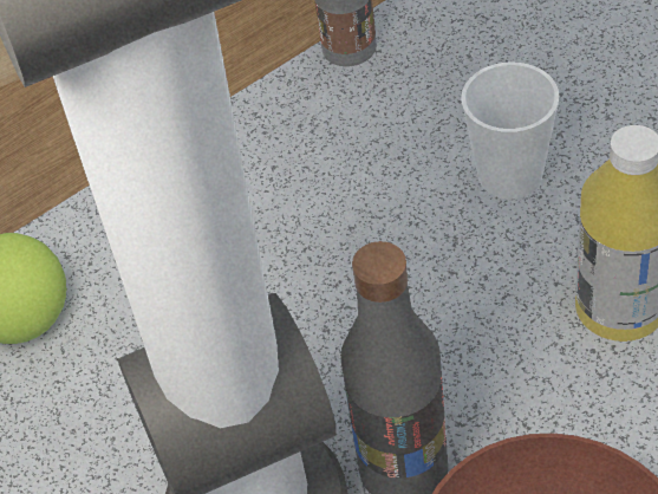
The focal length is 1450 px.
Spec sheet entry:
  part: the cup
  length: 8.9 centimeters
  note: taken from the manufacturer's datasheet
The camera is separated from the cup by 96.6 centimeters.
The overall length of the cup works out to 8.9 centimeters.
